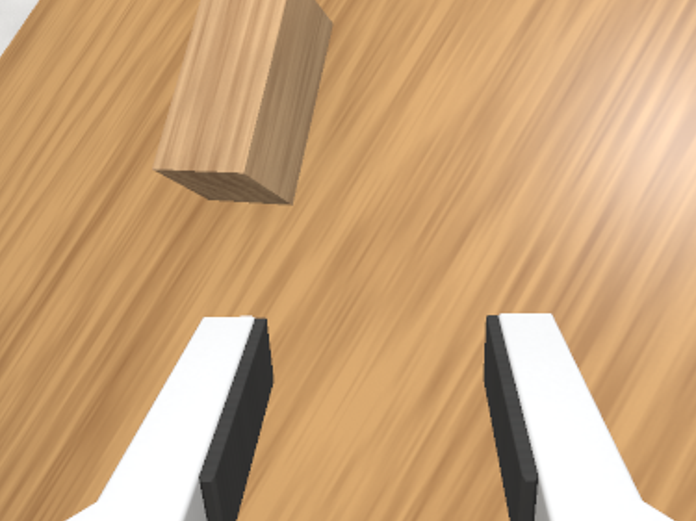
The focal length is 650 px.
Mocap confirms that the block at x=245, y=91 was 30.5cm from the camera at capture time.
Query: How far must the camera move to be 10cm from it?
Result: 20.5cm
